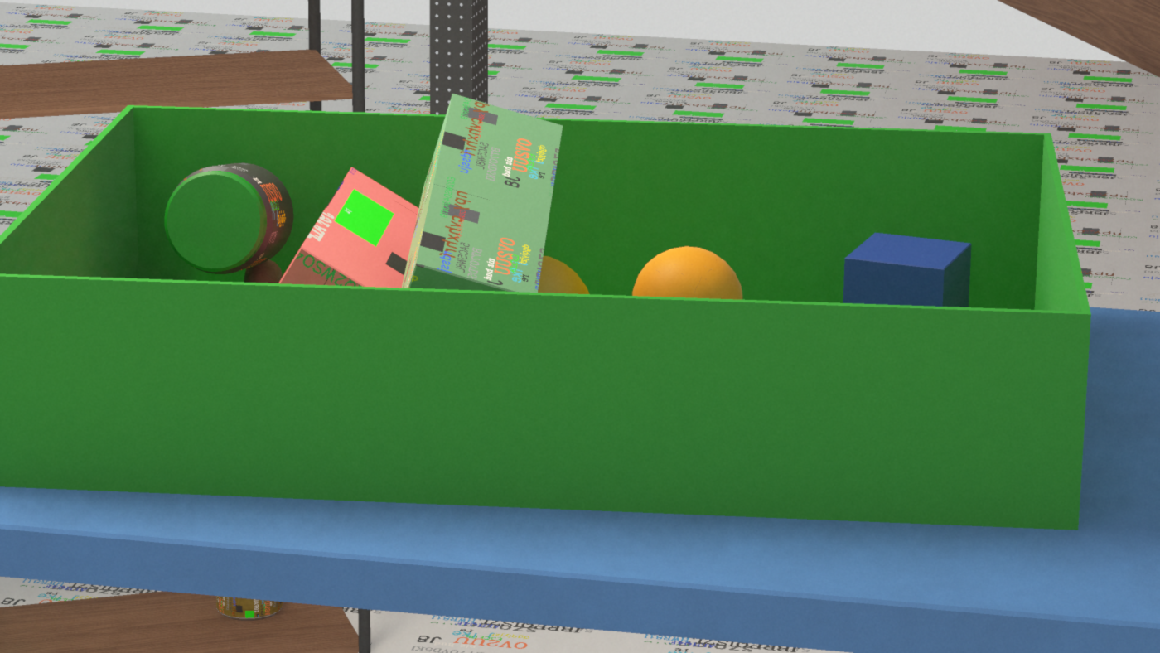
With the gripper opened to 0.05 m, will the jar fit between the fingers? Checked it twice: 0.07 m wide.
no
